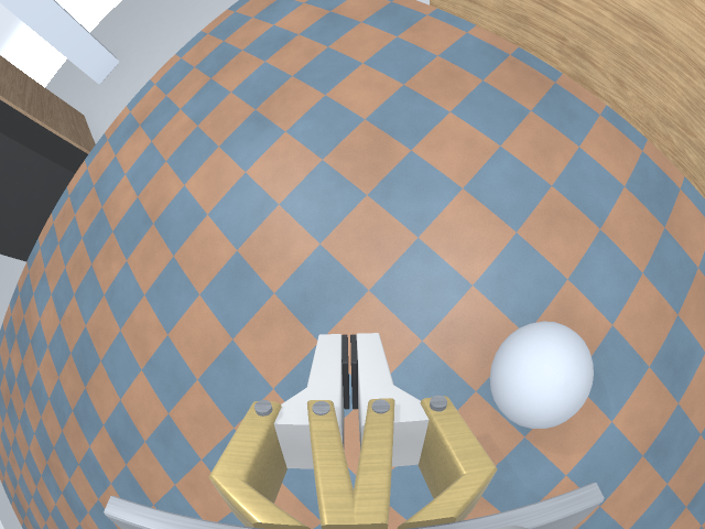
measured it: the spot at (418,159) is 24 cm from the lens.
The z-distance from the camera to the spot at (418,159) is 24 cm.
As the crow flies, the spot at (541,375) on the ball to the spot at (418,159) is 17.4 cm.
